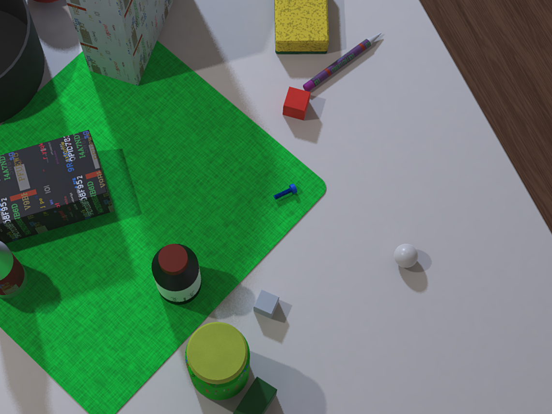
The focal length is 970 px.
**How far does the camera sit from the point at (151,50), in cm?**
roughly 117.5 cm

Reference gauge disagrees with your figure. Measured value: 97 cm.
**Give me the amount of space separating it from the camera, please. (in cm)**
97 cm

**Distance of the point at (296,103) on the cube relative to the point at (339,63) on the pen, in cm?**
roughly 6.9 cm

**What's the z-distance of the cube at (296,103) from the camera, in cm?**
roughly 93.9 cm

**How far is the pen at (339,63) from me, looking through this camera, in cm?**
roughly 96.9 cm

